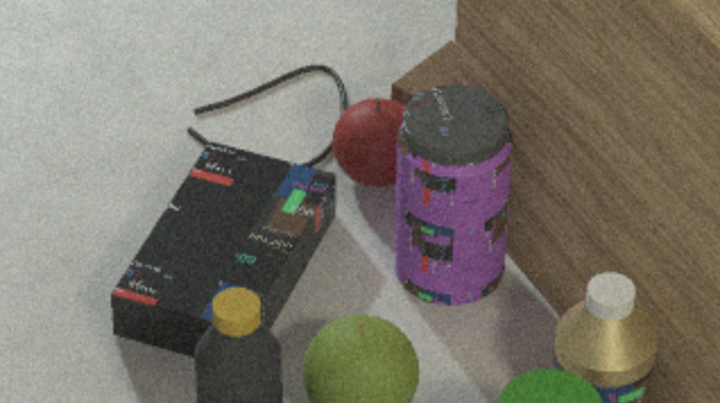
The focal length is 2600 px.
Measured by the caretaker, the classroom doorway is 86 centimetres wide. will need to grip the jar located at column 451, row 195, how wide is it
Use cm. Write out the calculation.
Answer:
Depth ≈ 175.3 cm
Edges: (396, 193), (507, 195)
Size in pixels = √((507 - 396)² + (195 - 193)²) = 111 px
Physical size = depth × size in pixels / focal length = 175.3 × 111 / 2600 = 7.5 cm
